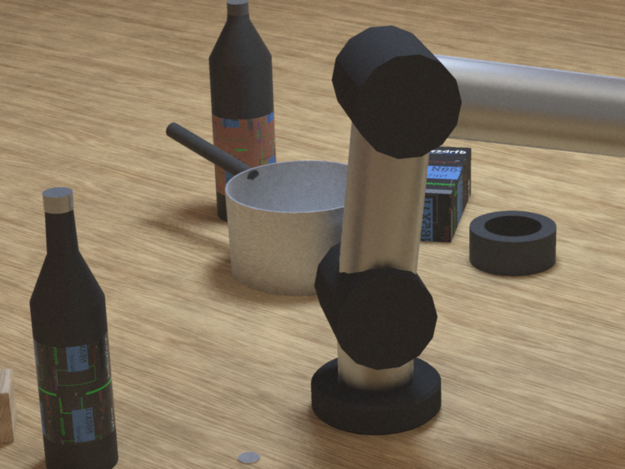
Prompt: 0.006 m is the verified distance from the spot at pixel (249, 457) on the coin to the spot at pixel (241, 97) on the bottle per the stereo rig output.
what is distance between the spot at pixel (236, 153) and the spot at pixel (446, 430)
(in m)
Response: Around 0.69 m, point to point.

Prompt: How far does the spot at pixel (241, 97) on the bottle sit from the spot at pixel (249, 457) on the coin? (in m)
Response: That 0.006 m doesn't fit this picture. I'd estimate 0.71 m.

